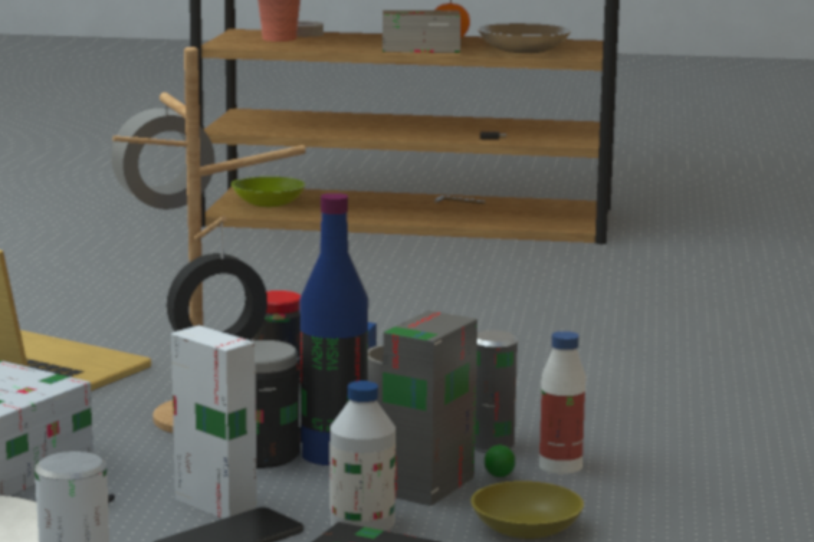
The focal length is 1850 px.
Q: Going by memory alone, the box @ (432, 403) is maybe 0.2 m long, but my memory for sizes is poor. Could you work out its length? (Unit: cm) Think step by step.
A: Depth ≈ 196.8 cm
Opposite edges: (430, 311), (430, 505)
Size in pixels = 505 - 311 = 194 px
True size = depth · size in pixels / focal length = 196.8 · 194 / 1850 = 20.6 cm
